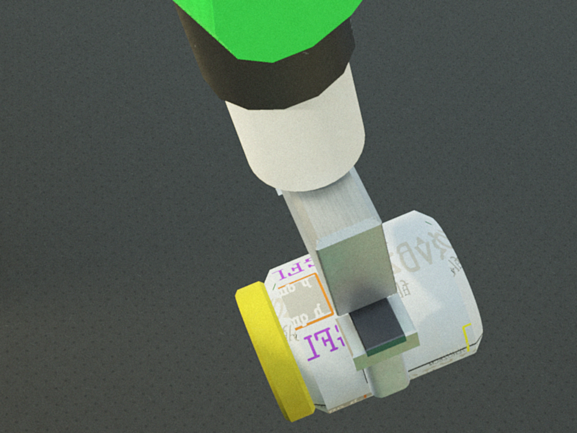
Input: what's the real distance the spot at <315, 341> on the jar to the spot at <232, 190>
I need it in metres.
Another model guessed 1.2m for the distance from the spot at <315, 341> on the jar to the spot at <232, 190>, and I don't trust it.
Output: Approximately 1.565m.
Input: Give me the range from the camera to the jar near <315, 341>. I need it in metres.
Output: About 0.509m.
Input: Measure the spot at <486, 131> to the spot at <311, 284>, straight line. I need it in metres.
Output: Looks like 1.843m.
